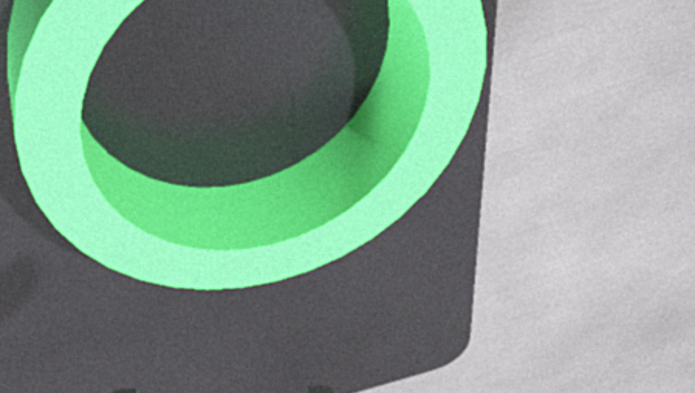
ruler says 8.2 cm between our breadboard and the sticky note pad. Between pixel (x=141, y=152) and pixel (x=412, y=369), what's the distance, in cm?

About 13.8 cm

